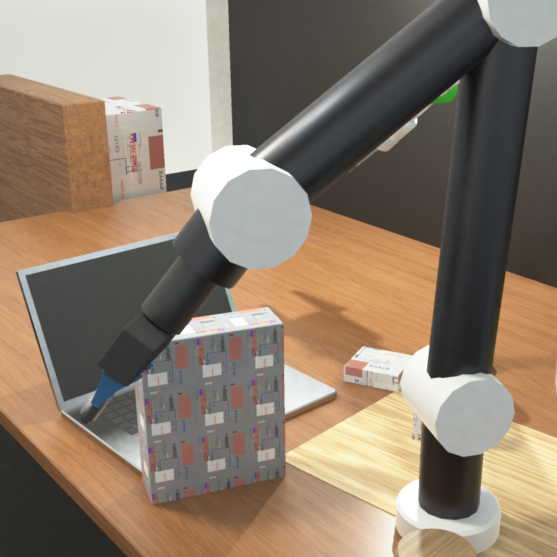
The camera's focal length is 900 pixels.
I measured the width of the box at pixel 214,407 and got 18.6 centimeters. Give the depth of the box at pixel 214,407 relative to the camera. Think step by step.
True size ≈ 18.6 cm (your figure)
Opposite edges: (137, 411), (284, 399)
Size in the image = √((284 − 137)² + (411 − 399)²) = 147 px
Depth = focal length × true size / size in the image = 900 × 18.6 / 147 = 113.9 cm
